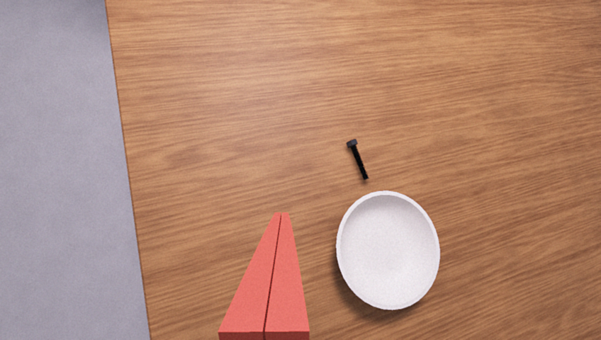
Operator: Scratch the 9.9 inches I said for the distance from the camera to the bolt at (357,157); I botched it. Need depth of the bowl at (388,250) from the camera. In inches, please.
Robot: Close to 8 inches.
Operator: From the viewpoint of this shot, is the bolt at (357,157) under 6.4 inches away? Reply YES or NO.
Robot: NO.
